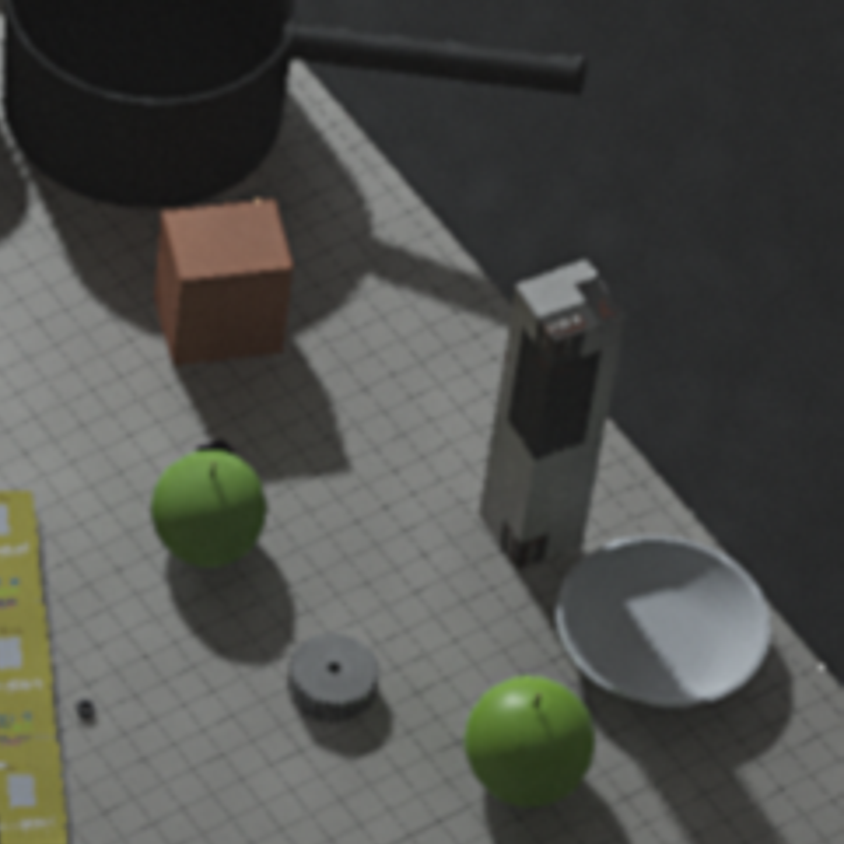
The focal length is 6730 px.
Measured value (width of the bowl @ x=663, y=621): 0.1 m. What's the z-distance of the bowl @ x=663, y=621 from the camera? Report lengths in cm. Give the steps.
Real size: about 10.0 cm (given)
Opposite edges: (558, 621), (768, 621)
Apparent size = 768 - 558 = 210 px
Distance = focal length * real size / apparent size = 6730 * 10.0 / 210 = 320.5 cm
